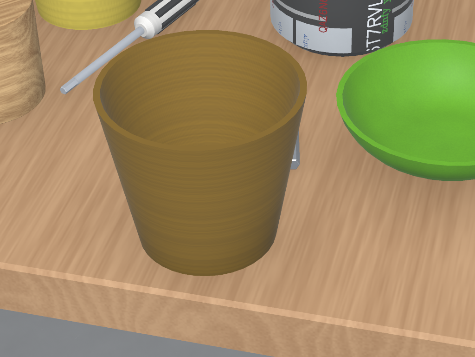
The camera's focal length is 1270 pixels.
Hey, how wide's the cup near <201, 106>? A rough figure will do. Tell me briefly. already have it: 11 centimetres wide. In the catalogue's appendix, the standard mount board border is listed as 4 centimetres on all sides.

11 centimetres

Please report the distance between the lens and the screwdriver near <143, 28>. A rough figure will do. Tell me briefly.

Depth: 95 centimetres.

